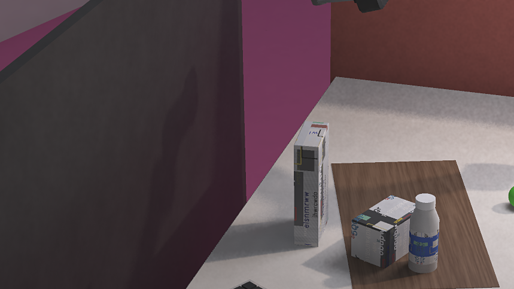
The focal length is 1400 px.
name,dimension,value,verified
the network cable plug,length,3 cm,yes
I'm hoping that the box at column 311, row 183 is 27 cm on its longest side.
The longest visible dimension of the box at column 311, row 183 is 19 cm.
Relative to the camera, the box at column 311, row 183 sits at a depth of 215 cm.
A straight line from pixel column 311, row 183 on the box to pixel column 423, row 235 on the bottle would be 19 cm long.
